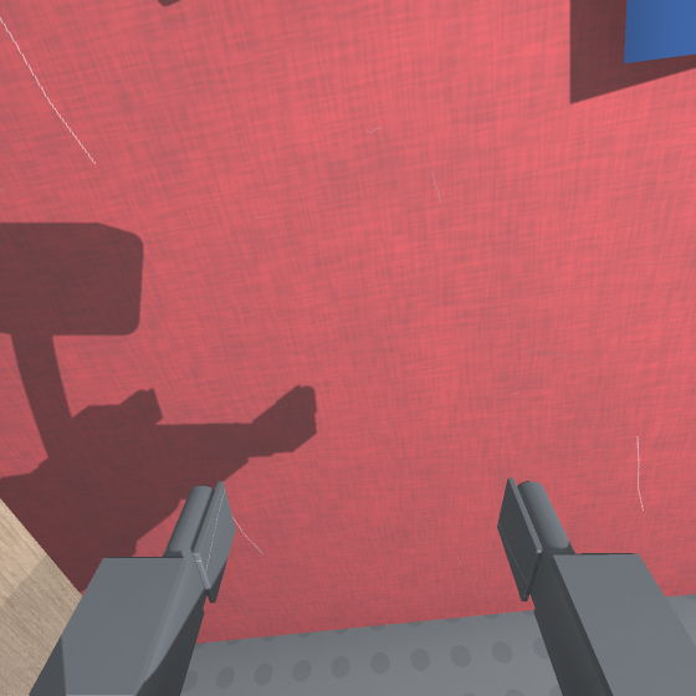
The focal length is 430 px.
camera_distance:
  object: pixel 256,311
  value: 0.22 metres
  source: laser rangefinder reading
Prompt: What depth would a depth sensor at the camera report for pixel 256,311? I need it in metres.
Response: 0.22 metres

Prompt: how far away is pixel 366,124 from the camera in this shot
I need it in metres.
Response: approx. 0.178 metres

